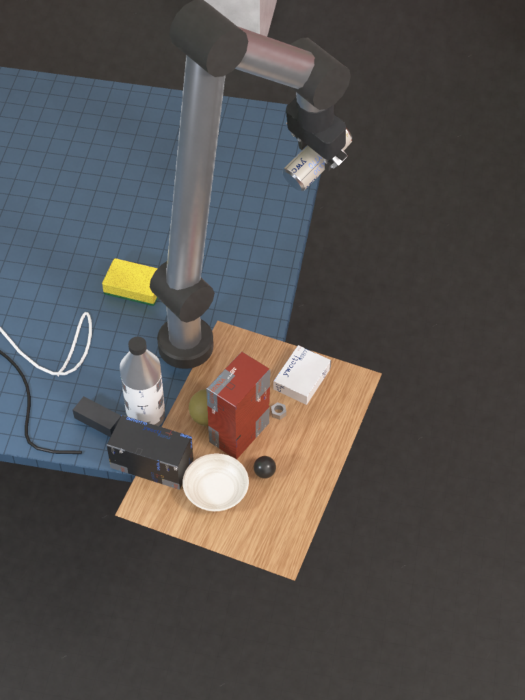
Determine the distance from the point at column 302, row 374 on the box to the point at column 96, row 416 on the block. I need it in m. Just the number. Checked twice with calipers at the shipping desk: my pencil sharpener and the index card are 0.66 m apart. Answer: 0.38
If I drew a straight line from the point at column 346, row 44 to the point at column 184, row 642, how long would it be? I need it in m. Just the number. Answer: 1.92
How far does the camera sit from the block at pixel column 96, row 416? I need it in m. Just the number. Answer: 2.32
